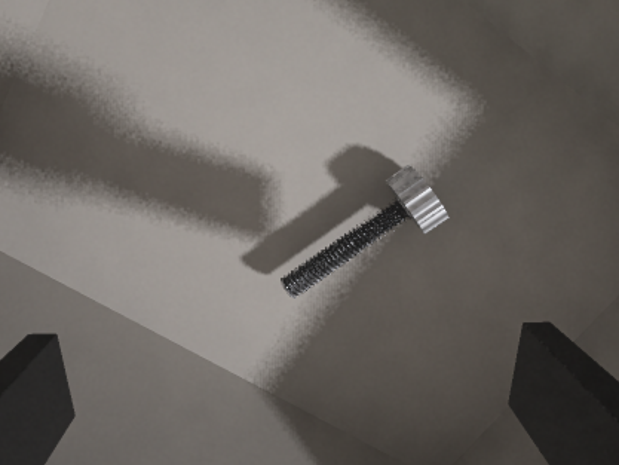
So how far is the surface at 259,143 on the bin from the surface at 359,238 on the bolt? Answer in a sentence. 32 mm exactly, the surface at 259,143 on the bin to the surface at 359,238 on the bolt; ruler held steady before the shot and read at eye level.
It comes to 32 mm.
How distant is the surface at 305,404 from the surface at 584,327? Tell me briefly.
80 mm
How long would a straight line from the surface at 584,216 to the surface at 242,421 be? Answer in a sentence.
It comes to 99 mm.
